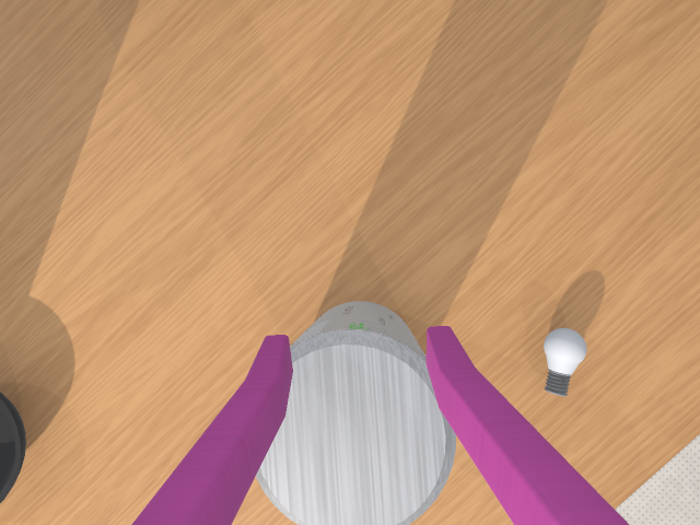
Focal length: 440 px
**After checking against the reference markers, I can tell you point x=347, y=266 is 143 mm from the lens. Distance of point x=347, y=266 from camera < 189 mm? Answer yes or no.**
Yes.

